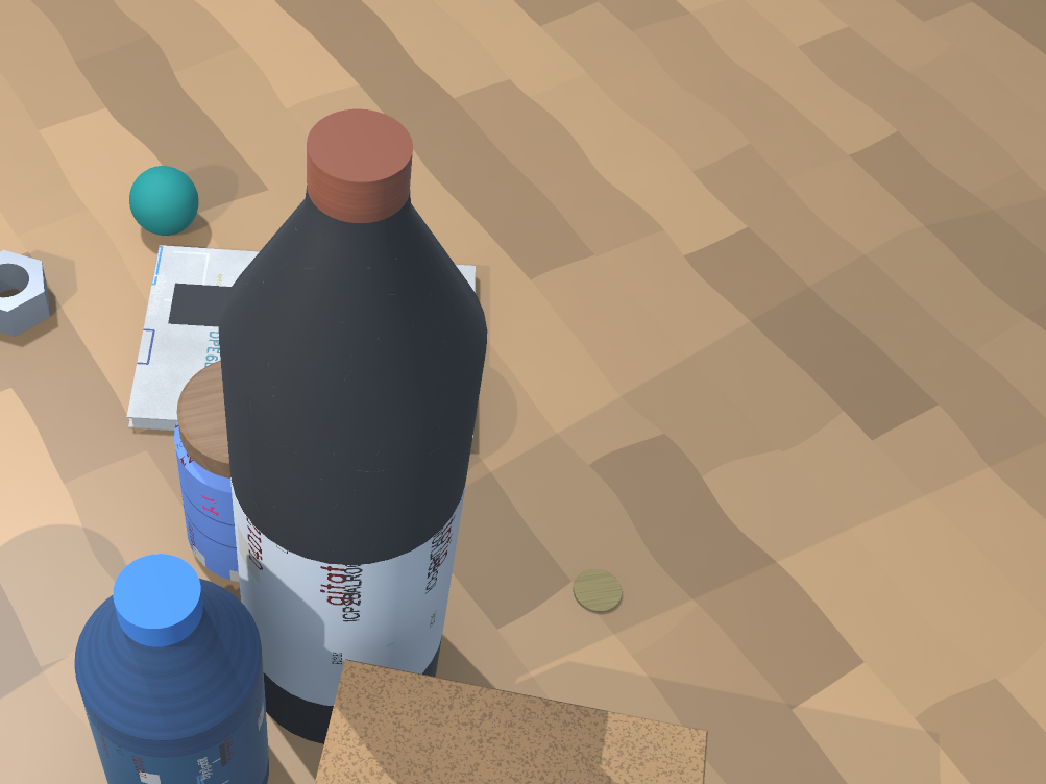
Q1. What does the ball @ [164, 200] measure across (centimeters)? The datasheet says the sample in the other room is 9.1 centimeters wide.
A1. 3.7 centimeters

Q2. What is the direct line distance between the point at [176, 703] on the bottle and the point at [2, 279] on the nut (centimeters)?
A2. 34.6 centimeters

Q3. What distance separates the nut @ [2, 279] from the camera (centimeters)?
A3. 75.8 centimeters

